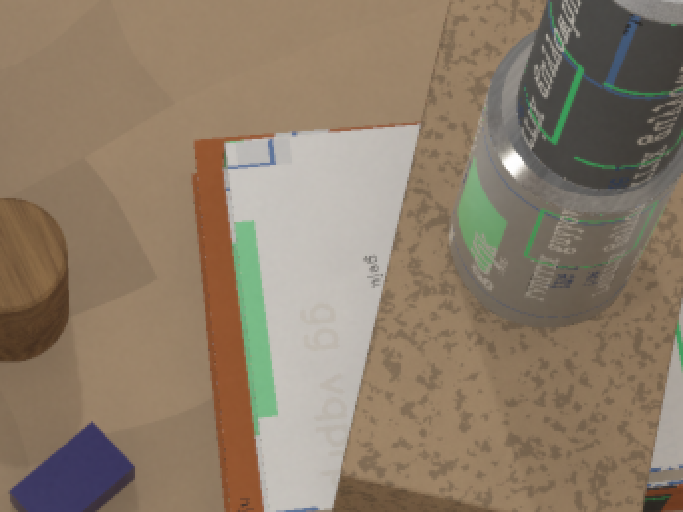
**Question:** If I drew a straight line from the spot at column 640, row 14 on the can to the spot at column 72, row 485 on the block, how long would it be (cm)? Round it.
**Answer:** 38 centimetres

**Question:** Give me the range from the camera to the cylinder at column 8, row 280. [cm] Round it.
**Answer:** 105 centimetres

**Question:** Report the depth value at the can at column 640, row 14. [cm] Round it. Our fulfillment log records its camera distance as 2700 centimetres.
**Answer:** 2700 centimetres can't be right. It looks like about 77 centimetres.

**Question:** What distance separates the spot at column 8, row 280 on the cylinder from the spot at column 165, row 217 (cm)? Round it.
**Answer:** 10 centimetres

